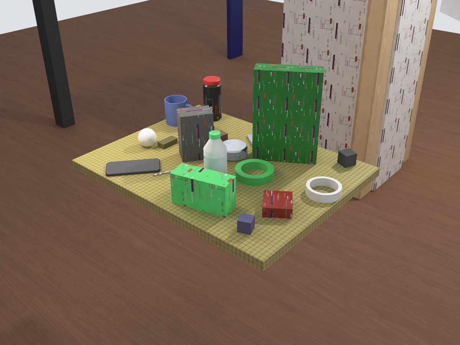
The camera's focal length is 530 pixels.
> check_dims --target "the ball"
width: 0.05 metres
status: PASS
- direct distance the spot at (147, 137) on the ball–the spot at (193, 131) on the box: 0.16 metres
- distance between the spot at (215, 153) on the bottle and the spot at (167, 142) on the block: 0.27 metres
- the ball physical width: 0.05 metres
